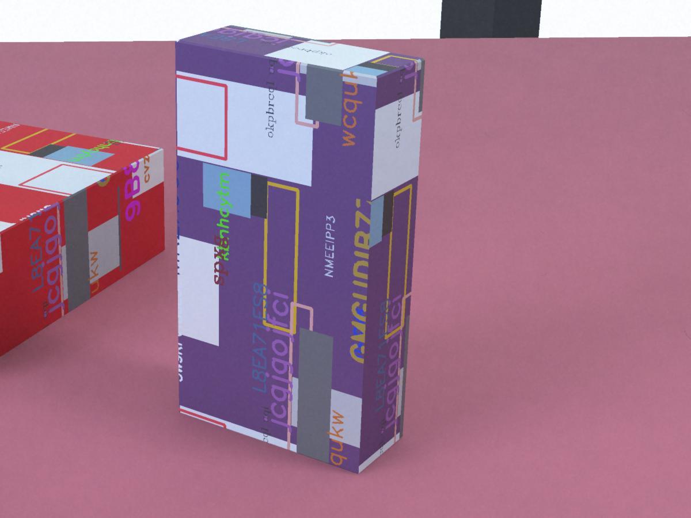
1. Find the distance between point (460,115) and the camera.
It's about 1071 mm away.
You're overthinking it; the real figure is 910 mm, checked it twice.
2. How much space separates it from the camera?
From what you told me, 910 mm.
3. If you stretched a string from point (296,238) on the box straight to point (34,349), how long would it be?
It comes to 157 mm.
